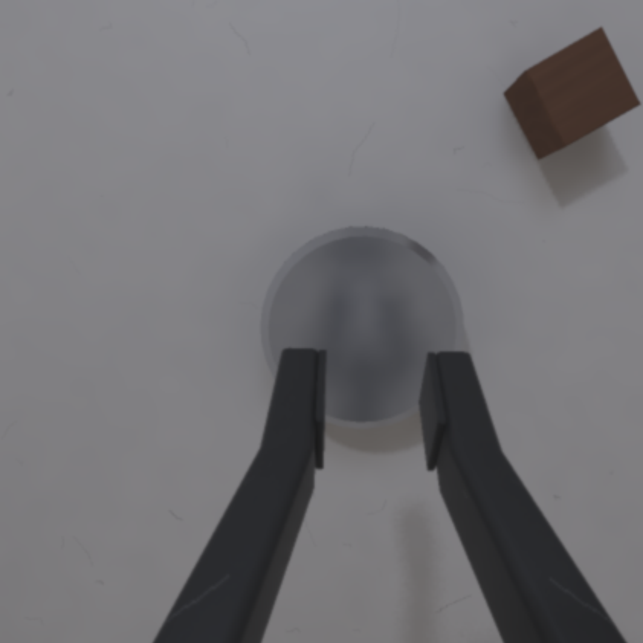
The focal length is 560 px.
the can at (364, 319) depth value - 9 inches
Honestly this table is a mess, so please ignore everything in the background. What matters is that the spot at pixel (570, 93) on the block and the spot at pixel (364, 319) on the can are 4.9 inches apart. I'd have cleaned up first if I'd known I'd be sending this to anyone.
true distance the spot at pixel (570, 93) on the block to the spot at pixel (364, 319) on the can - 4.9 inches
